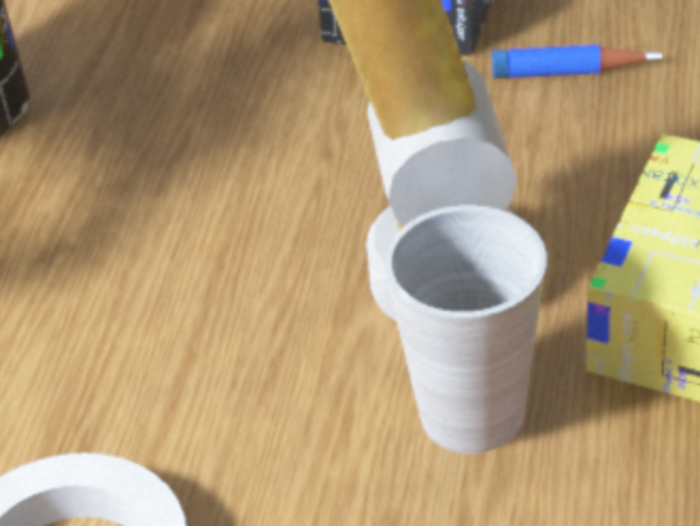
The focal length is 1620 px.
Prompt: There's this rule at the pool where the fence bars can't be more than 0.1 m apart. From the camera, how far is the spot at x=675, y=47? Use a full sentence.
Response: The distance from the camera to the spot at x=675, y=47 is 1.008 m.

